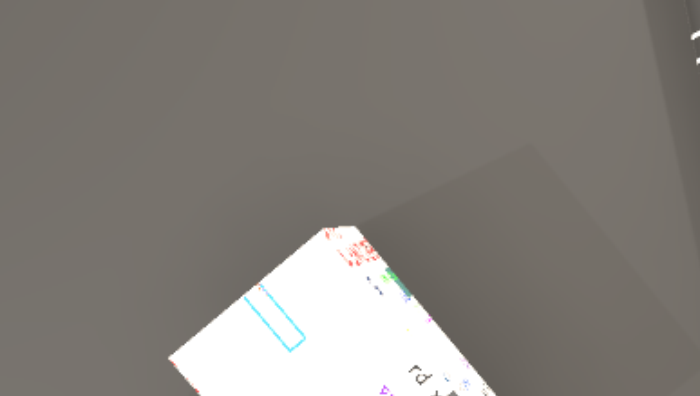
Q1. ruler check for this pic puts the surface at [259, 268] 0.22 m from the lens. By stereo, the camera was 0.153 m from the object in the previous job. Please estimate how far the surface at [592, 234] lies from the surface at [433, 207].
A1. about 0.049 m

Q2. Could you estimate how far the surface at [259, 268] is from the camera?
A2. 0.22 m

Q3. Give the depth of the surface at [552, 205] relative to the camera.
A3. about 0.2 m

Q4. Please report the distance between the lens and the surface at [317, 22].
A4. about 0.217 m

